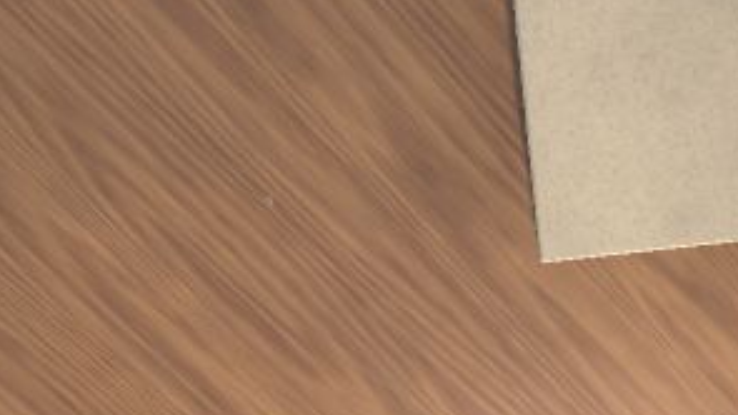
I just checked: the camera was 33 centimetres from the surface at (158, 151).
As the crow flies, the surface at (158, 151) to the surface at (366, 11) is 9.4 centimetres.
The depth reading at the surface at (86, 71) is 32.6 centimetres.
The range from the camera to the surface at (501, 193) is 31.4 centimetres.
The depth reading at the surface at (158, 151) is 33 centimetres.
